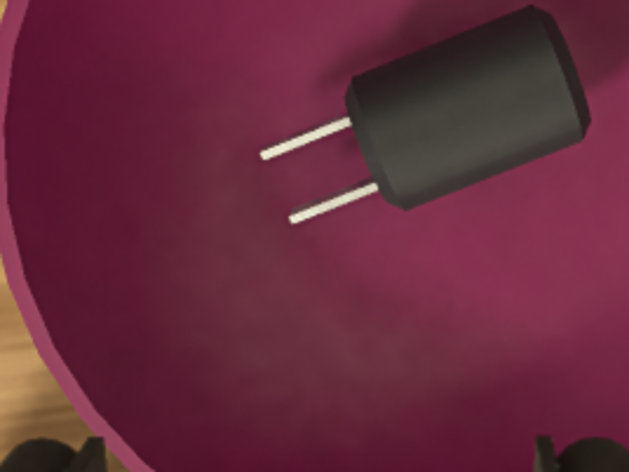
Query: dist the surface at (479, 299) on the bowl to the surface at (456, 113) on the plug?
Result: Roughly 50 mm.
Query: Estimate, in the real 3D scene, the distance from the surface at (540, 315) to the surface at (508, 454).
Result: They're about 29 mm apart.
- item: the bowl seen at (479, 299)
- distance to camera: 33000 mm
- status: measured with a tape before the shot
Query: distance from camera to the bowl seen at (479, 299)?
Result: Roughly 229 mm. The 33000 mm figure must have the wrong number or unit.
